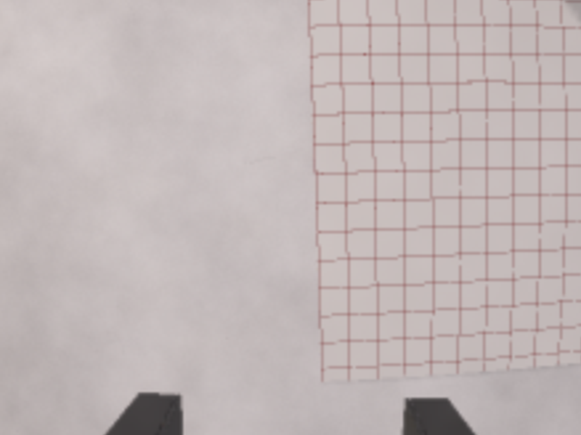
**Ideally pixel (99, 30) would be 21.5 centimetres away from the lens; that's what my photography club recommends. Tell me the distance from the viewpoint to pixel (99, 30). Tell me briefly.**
Maybe 28.8 centimetres.

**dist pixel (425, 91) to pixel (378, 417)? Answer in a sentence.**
That's roughly 15.6 centimetres.

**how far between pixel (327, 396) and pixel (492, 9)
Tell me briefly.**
Approximately 19.6 centimetres.

